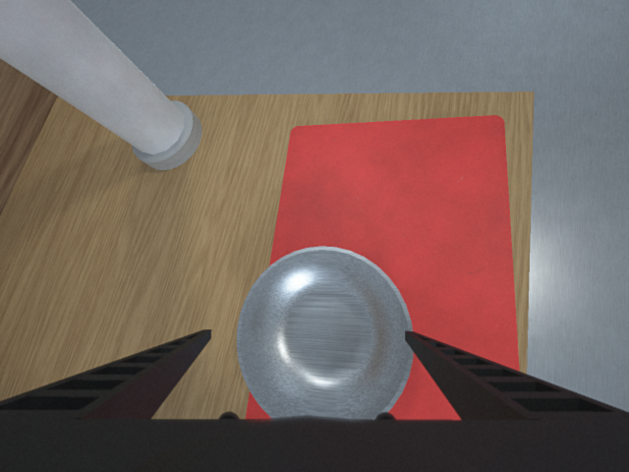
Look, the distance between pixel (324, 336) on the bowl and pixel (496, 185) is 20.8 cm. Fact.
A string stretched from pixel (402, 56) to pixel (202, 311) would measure 122.6 cm.
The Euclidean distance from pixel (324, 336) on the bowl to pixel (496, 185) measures 20.8 cm.
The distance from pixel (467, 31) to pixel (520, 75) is 27.4 cm.
